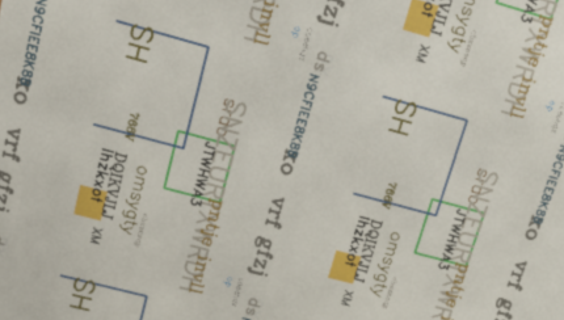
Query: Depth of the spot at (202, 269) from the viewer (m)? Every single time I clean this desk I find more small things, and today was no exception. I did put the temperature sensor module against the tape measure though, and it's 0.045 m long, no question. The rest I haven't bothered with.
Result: 0.263 m.
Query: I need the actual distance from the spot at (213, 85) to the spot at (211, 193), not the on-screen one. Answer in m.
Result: 0.035 m.
